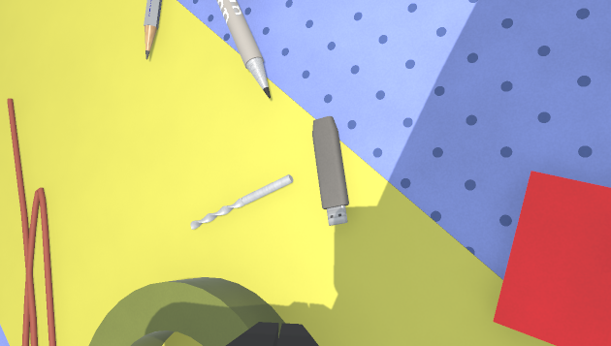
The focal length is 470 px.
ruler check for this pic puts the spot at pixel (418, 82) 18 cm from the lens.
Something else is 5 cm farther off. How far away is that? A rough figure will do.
23 cm
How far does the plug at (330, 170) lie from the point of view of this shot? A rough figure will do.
19 cm
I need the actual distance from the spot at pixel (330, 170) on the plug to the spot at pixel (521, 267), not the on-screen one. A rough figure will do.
8 cm
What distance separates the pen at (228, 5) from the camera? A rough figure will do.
22 cm
